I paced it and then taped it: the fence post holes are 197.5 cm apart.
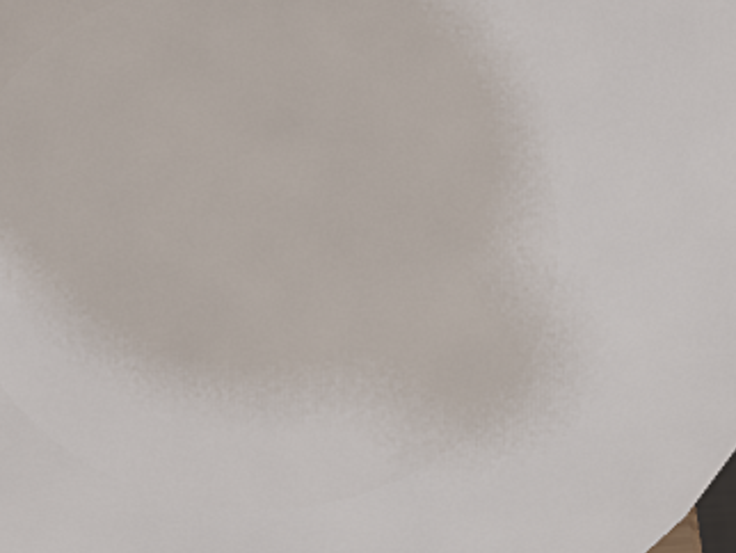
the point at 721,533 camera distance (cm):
167.1
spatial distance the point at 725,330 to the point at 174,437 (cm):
10.4
